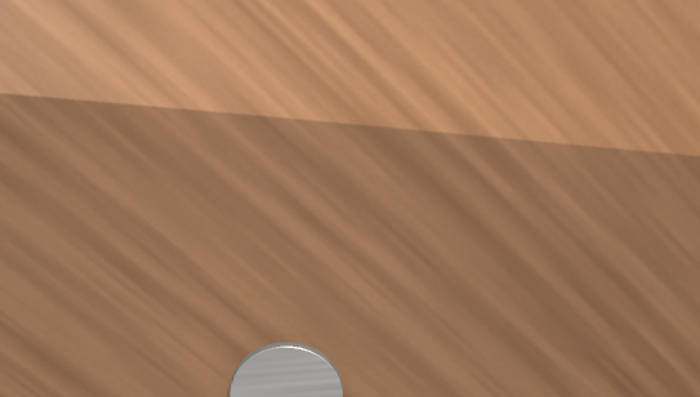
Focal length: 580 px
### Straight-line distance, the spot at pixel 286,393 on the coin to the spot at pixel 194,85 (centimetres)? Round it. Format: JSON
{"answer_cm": 6}

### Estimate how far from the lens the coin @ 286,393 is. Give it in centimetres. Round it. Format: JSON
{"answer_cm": 11}

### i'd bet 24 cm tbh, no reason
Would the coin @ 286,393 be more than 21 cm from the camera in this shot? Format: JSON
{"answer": false}

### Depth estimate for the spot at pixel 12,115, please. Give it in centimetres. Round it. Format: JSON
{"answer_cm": 9}

